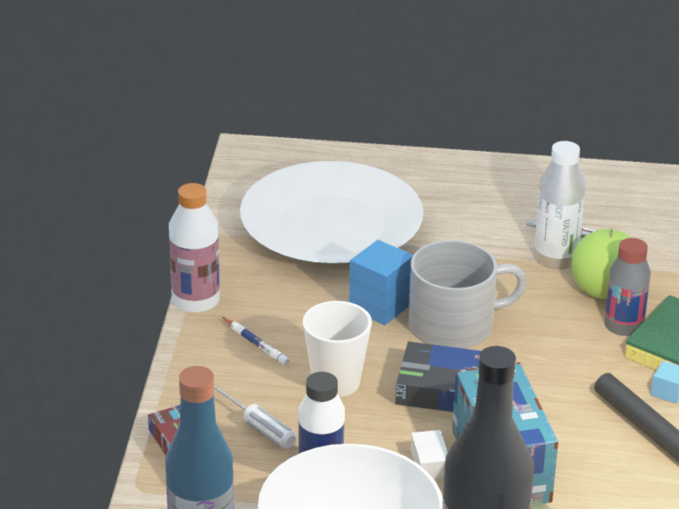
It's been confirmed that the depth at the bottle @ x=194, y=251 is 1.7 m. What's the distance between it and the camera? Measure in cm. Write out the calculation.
Distance from the camera ≈ 170.0 cm (from the question)
Answer: 170.0 cm
